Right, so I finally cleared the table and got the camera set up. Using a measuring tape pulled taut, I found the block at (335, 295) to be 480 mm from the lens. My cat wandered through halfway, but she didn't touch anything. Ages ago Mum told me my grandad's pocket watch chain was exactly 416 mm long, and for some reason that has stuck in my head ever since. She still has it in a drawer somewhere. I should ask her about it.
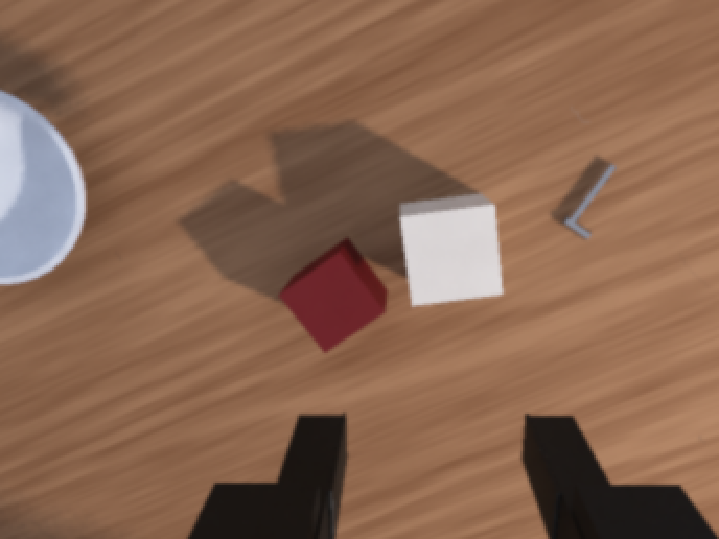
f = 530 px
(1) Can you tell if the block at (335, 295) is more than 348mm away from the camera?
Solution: Yes.
